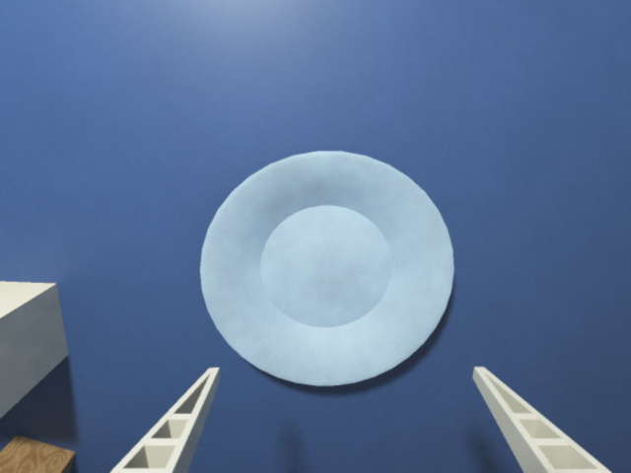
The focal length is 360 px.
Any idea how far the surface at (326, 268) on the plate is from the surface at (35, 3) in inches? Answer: 8.1 inches
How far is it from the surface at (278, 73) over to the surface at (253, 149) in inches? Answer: 1.7 inches
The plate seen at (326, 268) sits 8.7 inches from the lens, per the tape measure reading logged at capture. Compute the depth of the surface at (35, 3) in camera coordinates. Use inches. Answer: 7.1 inches
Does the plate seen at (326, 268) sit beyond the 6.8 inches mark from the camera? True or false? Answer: True
